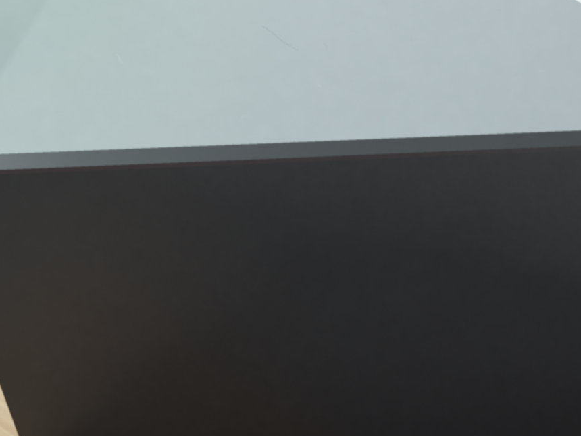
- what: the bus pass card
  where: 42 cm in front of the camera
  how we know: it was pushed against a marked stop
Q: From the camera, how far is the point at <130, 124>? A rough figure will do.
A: 80 cm.
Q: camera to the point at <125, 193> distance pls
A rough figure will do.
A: 39 cm.
